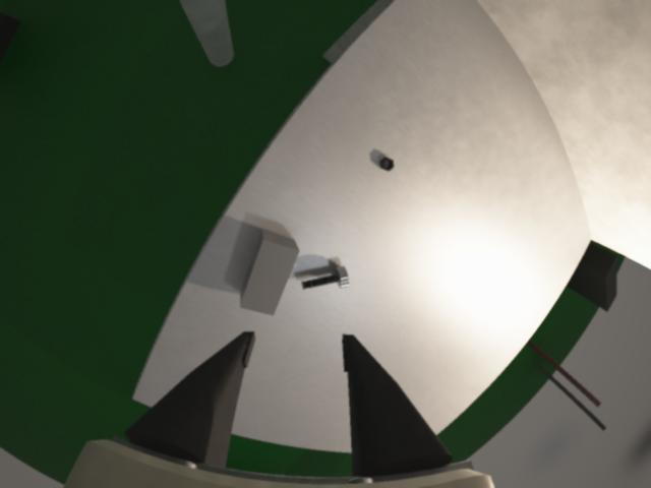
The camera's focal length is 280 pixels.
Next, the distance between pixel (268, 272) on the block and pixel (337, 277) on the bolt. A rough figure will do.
10 cm
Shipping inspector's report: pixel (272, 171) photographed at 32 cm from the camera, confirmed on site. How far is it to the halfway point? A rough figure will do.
16 cm
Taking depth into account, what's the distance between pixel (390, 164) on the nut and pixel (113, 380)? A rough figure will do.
172 cm
